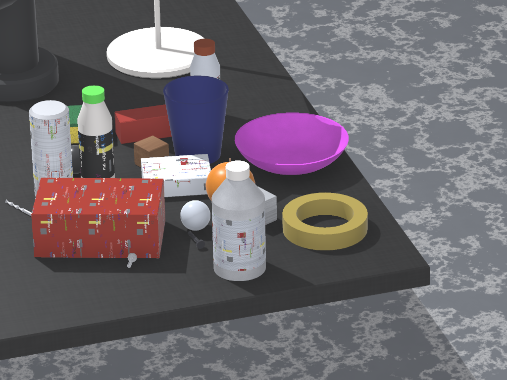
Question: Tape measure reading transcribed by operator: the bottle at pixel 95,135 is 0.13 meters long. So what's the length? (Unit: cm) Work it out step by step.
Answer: True span = 13.0 cm (your figure)
There's nothing to calculate: the length is 13.0 cm.
